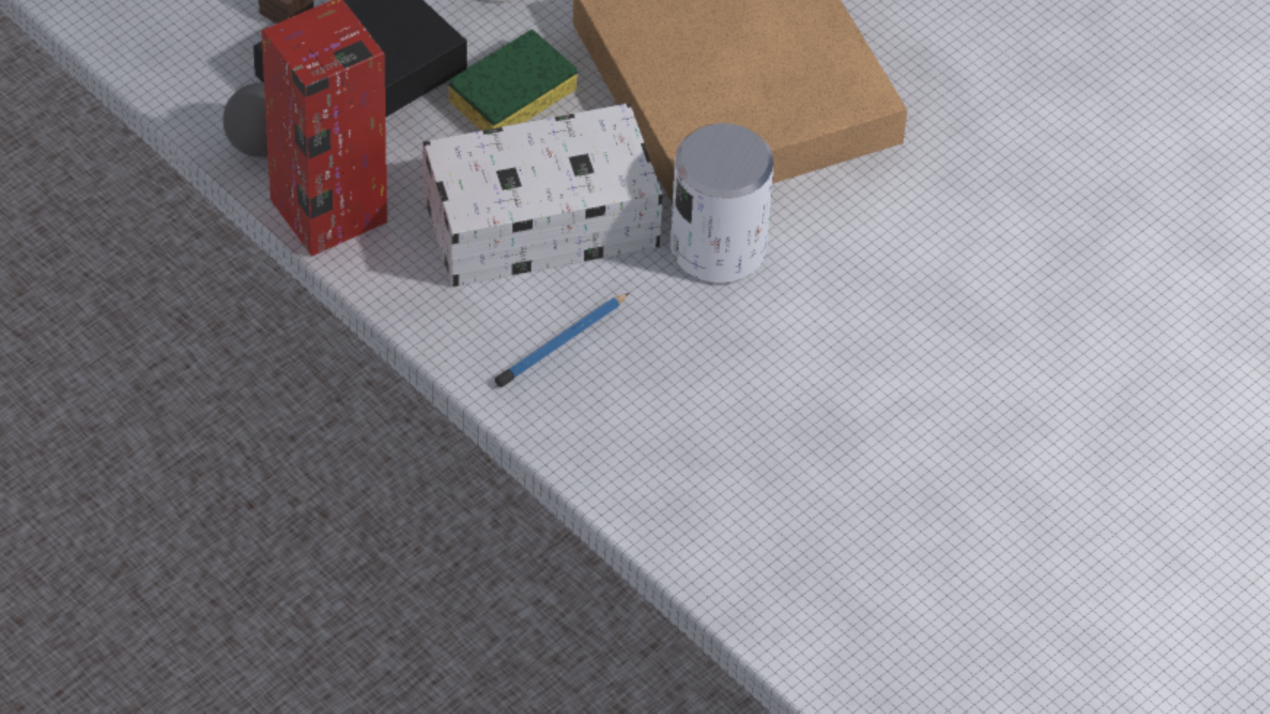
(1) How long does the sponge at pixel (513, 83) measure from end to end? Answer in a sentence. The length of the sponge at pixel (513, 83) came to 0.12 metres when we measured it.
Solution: The stated value is 0.12 metres.
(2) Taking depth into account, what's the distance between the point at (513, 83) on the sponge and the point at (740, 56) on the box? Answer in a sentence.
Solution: I get 0.24 metres.
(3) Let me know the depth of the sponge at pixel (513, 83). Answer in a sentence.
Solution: The depth is 4.44 metres.
